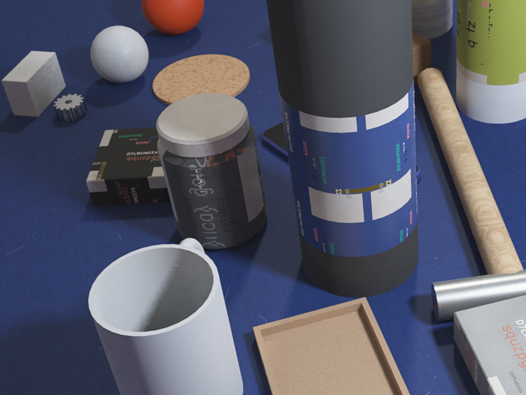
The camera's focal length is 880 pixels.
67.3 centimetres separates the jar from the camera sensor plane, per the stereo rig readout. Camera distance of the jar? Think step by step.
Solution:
Distance ≈ 67.3 cm (as stated)
So the depth is 67.3 cm.
